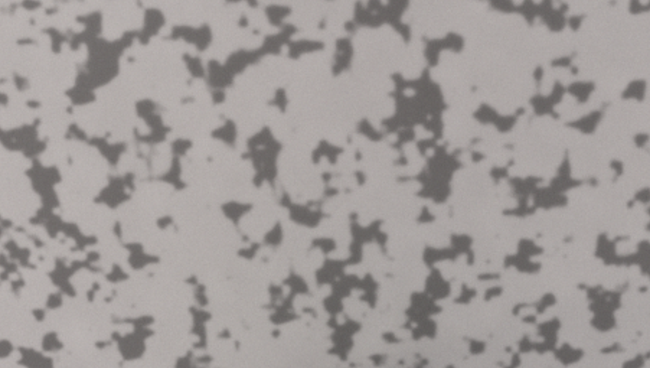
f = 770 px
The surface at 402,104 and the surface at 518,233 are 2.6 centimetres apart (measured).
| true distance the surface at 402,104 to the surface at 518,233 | 2.6 centimetres |
